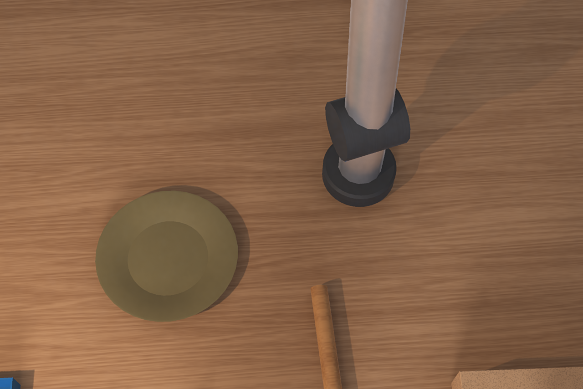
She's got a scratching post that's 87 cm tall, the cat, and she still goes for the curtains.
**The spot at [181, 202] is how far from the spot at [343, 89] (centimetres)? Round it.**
33 cm.

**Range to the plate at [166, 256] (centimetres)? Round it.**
127 cm.

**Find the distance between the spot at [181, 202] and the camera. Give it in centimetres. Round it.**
130 cm.

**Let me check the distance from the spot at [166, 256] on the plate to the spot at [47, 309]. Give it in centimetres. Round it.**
19 cm.

